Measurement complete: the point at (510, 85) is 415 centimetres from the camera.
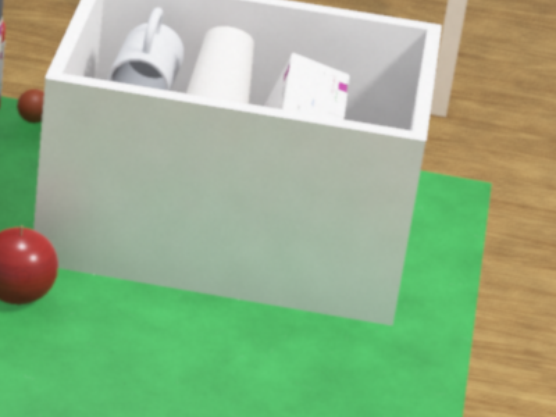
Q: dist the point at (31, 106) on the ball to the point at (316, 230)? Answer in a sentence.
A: It comes to 45 centimetres.
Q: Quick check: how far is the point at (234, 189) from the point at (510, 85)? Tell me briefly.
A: Straight line: 197 centimetres.
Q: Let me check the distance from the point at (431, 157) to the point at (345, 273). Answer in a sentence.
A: It comes to 162 centimetres.
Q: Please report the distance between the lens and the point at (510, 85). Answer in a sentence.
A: It's 415 centimetres away.
